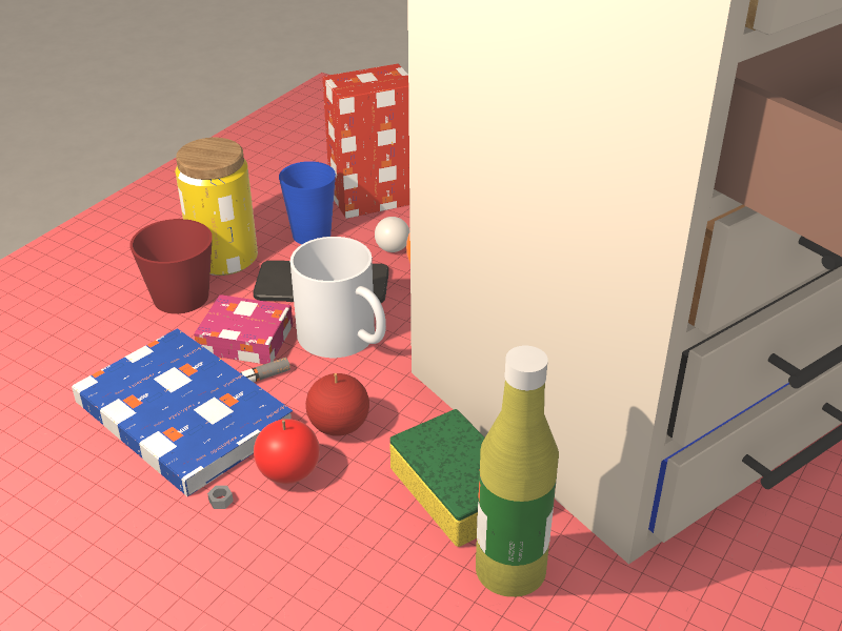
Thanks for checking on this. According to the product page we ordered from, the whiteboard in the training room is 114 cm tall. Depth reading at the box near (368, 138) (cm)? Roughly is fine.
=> 128 cm
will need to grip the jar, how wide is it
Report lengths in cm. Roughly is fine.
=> 8 cm
